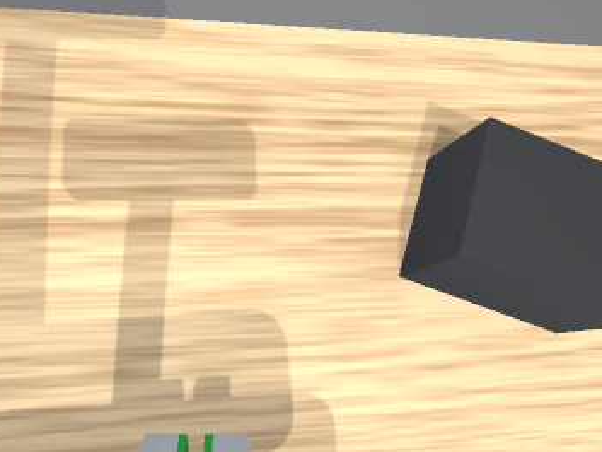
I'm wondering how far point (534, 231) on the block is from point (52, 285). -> 16.2 cm
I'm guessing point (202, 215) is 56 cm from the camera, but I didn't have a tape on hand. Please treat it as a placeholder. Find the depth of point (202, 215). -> 23.2 cm
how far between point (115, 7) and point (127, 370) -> 13.6 cm
